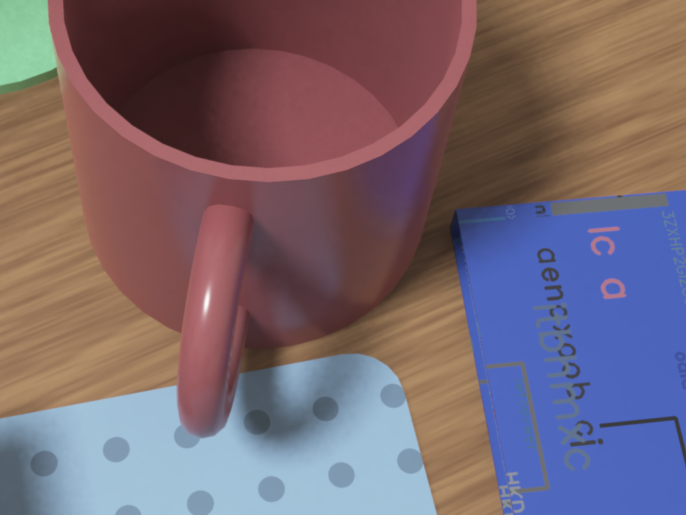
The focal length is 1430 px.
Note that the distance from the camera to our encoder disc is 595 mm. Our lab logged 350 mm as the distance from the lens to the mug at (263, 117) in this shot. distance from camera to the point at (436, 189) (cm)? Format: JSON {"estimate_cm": 35}
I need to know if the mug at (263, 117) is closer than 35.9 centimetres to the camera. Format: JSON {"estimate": true}
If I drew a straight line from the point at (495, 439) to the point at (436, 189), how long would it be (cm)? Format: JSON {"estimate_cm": 6.5}
